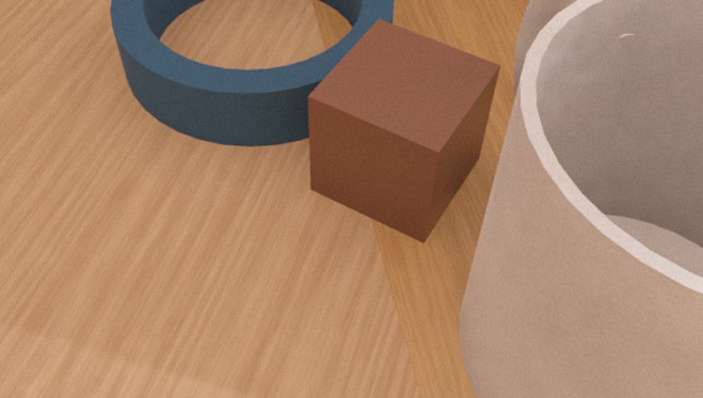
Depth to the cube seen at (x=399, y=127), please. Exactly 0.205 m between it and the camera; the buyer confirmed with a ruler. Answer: The cube seen at (x=399, y=127) is at a depth of 0.205 m.
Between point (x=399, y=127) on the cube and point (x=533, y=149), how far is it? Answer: The 3D distance between point (x=399, y=127) on the cube and point (x=533, y=149) comes to 0.071 m.
